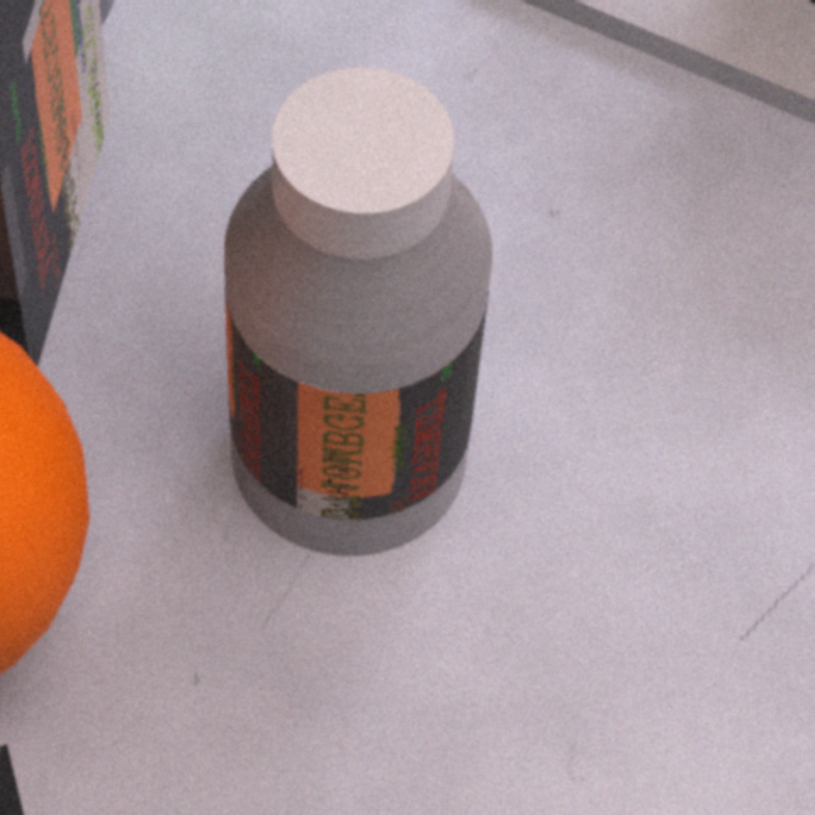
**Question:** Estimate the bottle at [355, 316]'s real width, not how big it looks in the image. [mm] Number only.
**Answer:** 45

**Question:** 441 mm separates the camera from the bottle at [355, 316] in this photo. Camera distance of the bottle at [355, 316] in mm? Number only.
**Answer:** 441

